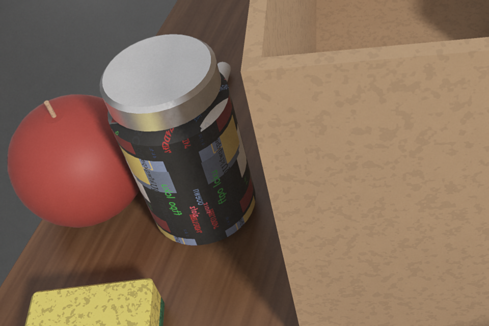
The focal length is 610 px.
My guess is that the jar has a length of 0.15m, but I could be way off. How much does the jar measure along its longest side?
0.113m
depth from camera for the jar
0.274m
